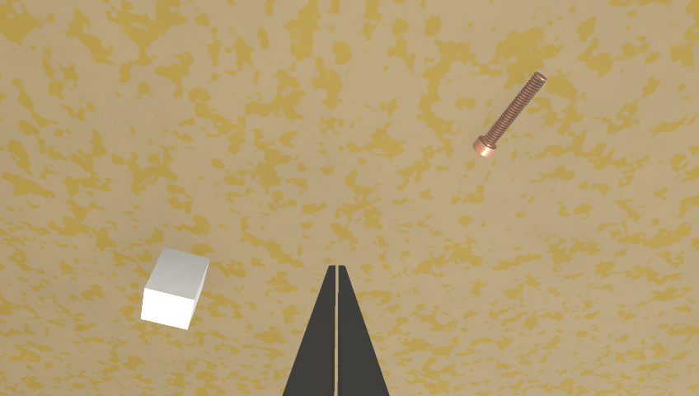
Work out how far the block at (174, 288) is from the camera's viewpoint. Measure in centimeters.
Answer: about 24.5 centimeters
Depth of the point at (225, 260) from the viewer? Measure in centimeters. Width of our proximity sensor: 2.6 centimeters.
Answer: about 26.8 centimeters
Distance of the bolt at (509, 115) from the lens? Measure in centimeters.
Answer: about 19.5 centimeters
